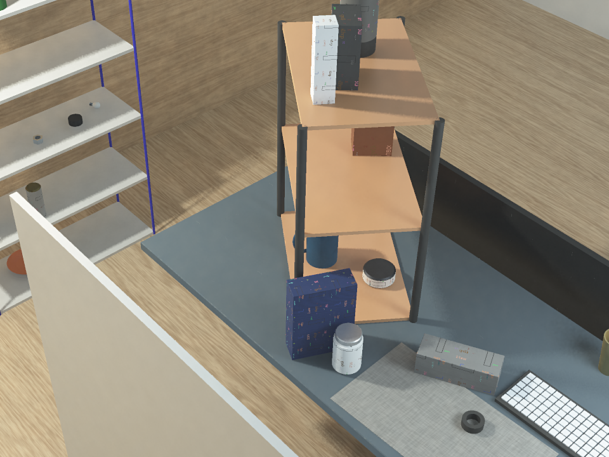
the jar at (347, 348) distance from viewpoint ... 226 cm
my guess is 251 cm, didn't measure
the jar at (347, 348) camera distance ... 226 cm
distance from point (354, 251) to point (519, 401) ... 62 cm
